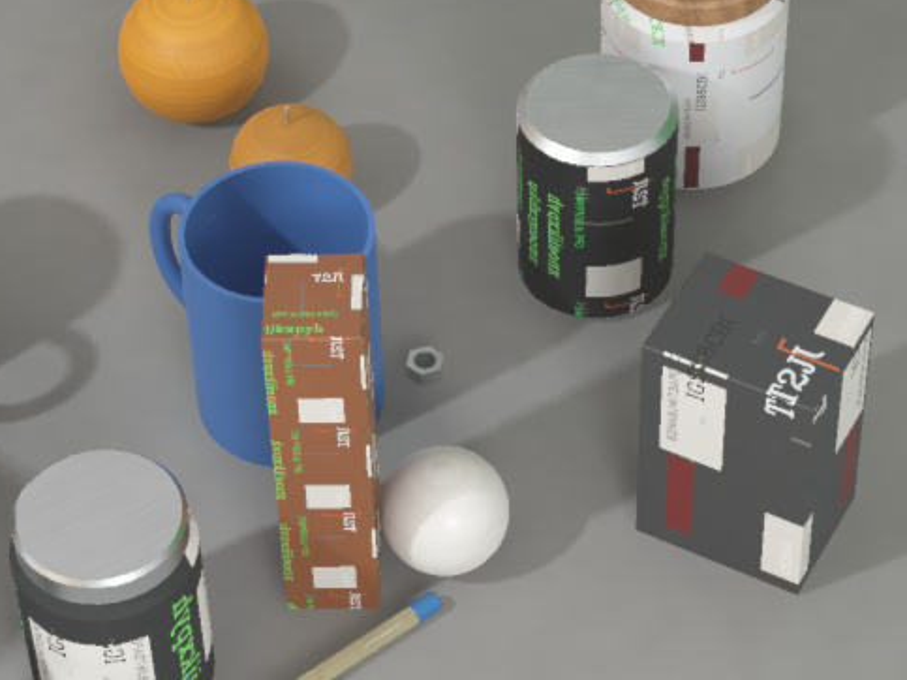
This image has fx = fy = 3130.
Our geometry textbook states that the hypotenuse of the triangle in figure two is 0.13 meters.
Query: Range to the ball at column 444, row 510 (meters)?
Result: I'd say 1.34 meters.
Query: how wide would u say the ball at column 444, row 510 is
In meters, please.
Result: Approximately 0.06 meters.
